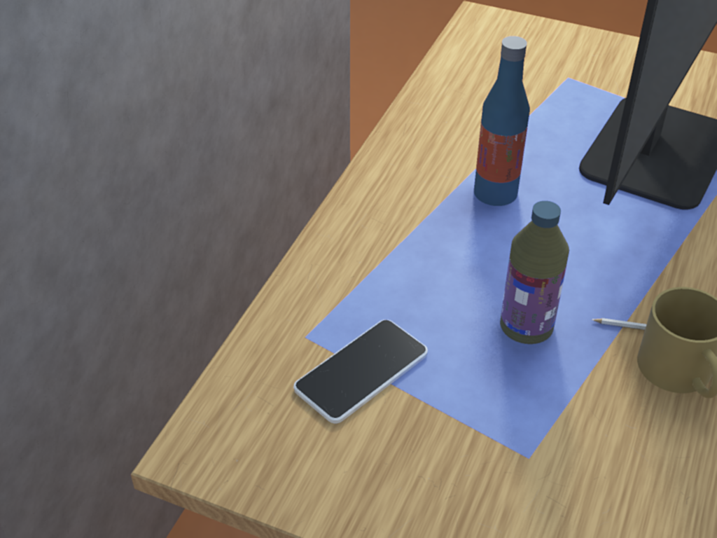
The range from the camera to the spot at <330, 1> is 176.9 centimetres.
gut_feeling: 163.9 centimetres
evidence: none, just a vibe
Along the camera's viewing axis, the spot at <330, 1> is 176.9 centimetres out.
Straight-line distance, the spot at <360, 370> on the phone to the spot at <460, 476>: 16.9 centimetres.
